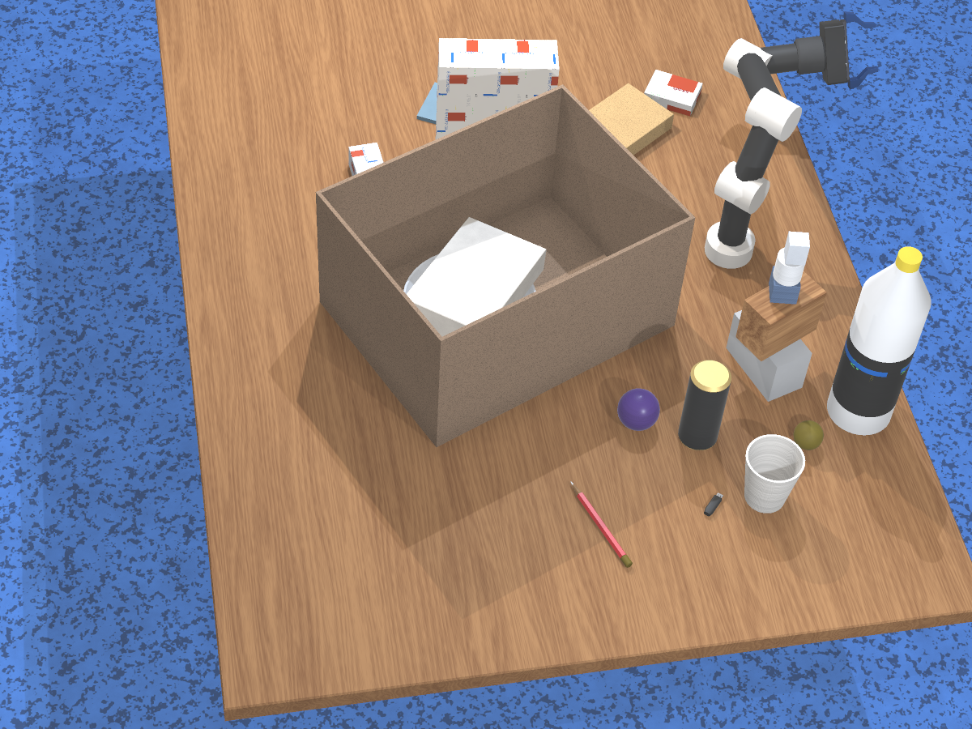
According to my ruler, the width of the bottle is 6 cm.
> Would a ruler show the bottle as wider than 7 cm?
No
